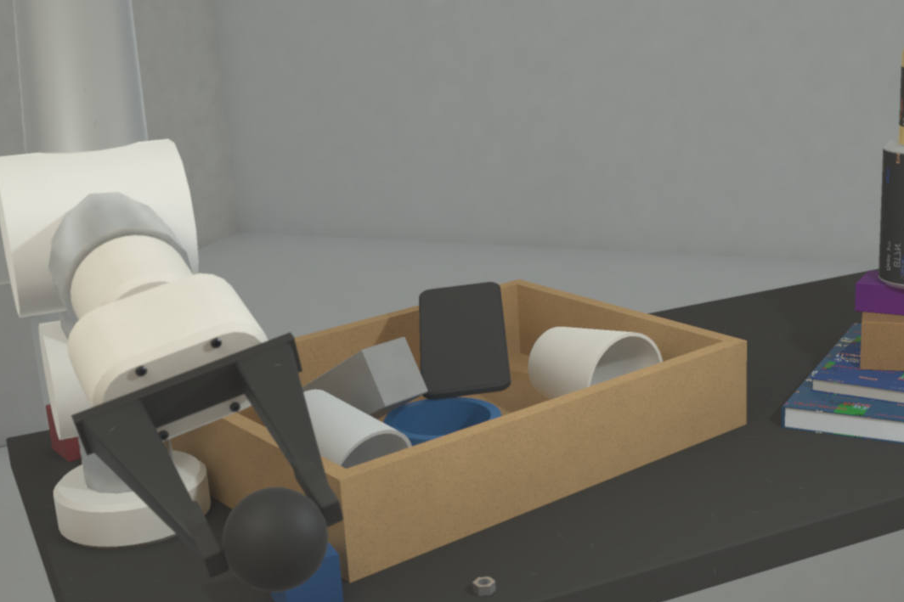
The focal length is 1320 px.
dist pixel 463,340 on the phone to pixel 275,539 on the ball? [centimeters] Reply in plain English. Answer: Between pixel 463,340 on the phone and pixel 275,539 on the ball, the distance is 64 cm.
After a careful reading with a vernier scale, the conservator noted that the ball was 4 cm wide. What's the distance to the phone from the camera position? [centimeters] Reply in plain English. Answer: The camera is separated from the phone by 116.7 cm.
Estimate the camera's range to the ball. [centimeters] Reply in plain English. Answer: The distance between the lens and the ball is 50.7 cm.
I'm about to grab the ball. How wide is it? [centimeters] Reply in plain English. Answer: The ball has a width of 4 cm.
